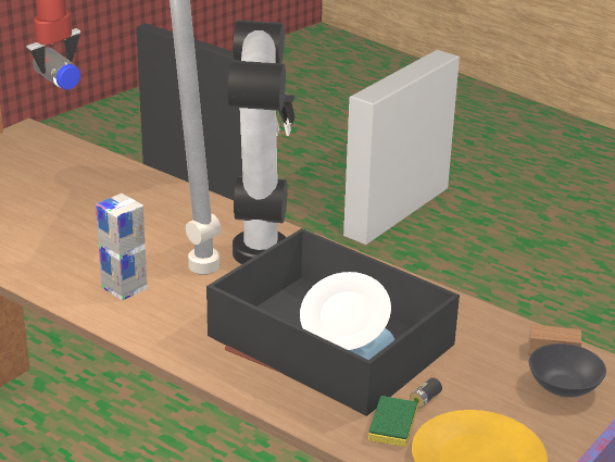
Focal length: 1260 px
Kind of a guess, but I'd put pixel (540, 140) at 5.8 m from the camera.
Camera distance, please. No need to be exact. Its depth is about 5.1 m.
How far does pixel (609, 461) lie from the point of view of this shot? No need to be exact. Its depth is about 2.1 m.
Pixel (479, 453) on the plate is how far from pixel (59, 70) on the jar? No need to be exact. About 1.3 m.
